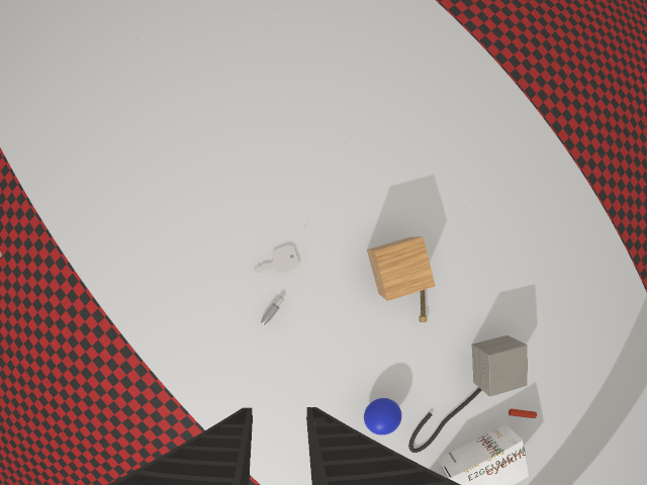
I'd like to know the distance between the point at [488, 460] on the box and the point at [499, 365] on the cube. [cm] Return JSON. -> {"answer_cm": 12}
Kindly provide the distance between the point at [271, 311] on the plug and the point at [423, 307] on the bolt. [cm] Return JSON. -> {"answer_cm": 17}
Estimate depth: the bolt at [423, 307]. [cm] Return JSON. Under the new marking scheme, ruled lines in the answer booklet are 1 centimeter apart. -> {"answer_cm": 42}
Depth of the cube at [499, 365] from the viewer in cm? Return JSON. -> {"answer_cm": 38}
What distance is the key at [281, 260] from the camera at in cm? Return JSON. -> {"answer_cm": 41}
